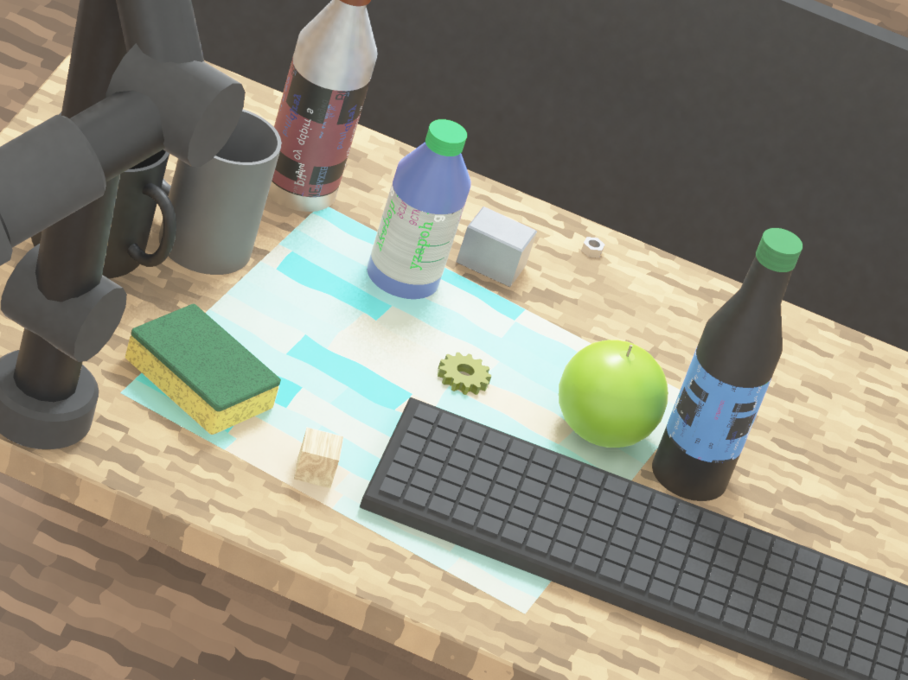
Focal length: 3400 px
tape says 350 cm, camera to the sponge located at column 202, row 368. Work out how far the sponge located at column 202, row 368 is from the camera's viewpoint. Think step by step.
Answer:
Depth ≈ 350.0 cm (your figure)
Answer: 350.0 cm
